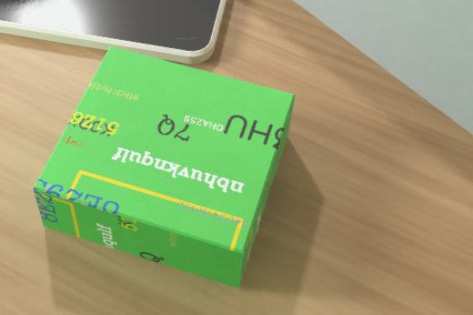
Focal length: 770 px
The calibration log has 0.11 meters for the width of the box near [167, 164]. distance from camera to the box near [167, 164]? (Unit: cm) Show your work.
Actual size ≈ 11.0 cm (as stated)
Edge pixels: (66, 127), (268, 192)
Size in pixels = √((268 - 66)² + (192 - 127)²) = 212 px
Depth = focal length · actual size / size in pixels = 770 · 11.0 / 212 = 40.0 cm
